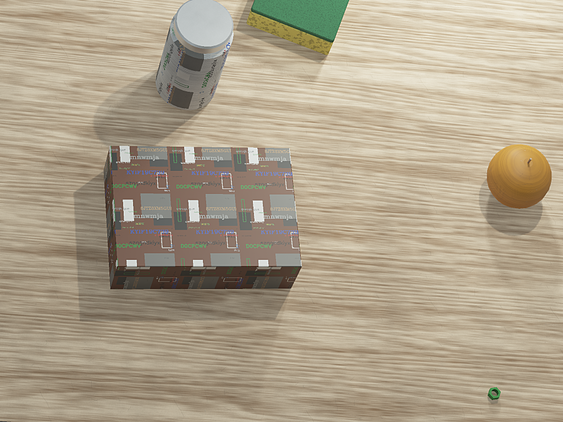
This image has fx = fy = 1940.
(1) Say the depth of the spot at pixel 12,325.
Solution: 221 centimeters
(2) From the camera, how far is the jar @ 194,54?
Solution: 226 centimeters
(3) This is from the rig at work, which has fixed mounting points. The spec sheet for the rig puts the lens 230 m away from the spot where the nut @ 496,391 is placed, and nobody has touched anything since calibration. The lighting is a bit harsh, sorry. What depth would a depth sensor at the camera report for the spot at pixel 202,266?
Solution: 221 centimeters
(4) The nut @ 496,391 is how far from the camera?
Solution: 230 m can't be right. It looks like about 228 centimeters.
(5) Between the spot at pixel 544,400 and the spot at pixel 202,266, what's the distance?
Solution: 44 centimeters
